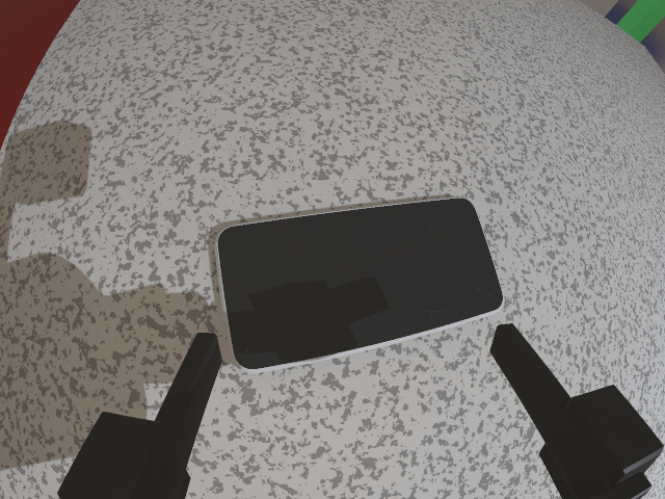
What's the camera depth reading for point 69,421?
Close to 0.12 m.

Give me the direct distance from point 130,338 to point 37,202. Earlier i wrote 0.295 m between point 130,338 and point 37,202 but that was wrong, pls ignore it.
I'd say 0.11 m.

